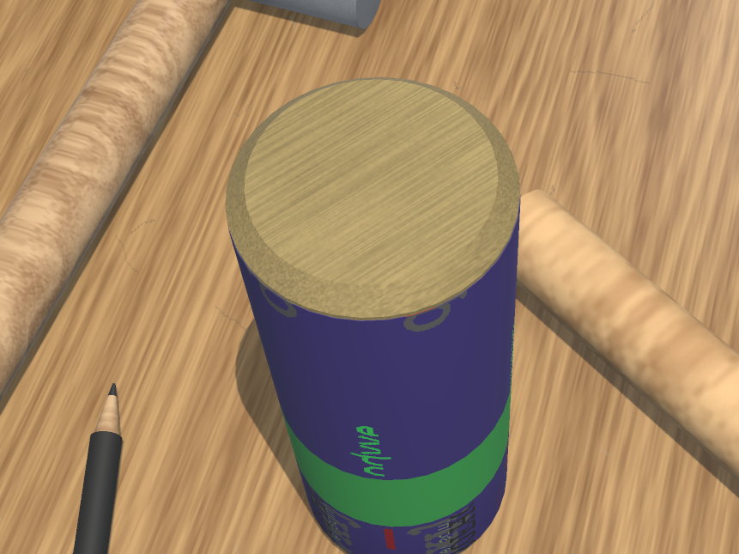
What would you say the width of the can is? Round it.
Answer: roughly 0.05 meters
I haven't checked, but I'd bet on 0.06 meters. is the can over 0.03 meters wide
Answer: Yes
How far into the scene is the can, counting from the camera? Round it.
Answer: Roughly 0.22 meters from the viewpoint.
